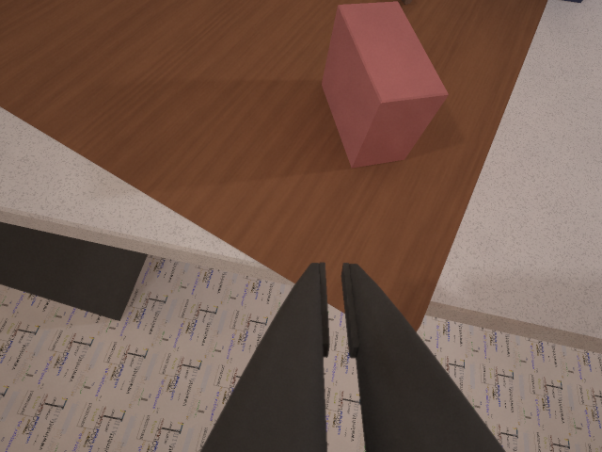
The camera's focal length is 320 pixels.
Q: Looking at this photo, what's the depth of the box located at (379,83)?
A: 16.5 cm
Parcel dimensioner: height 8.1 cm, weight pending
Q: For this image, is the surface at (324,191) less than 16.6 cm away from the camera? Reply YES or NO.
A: NO
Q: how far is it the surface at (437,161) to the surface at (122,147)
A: 20.9 cm
